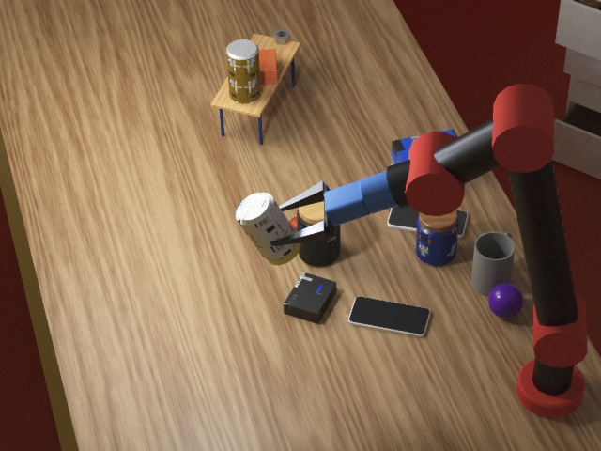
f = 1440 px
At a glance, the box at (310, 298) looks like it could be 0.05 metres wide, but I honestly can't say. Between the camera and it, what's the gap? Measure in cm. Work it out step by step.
Physical size: about 7.9 cm
Opposite edges: (292, 287), (327, 307)
Size in pixels = sqrt((327 - 292)^2 + (307 - 287)^2) = 40 px
Distance from the camera = focal length * physical size / size in pixels = 1440 * 7.9 / 40 = 284.4 cm
